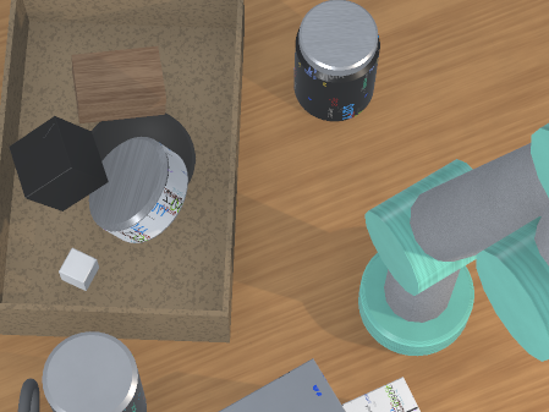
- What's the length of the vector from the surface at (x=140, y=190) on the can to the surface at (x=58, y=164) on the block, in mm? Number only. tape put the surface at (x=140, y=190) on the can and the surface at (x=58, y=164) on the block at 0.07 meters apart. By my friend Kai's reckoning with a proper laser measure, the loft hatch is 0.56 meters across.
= 70
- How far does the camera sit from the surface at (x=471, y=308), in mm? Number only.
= 1381
